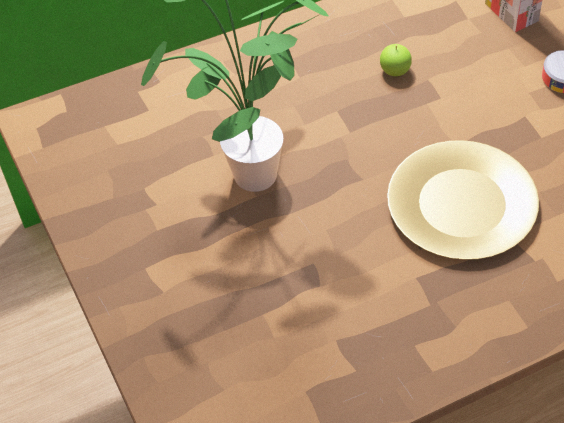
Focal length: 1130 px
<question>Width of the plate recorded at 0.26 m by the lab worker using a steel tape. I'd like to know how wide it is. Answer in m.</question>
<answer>0.26 m</answer>
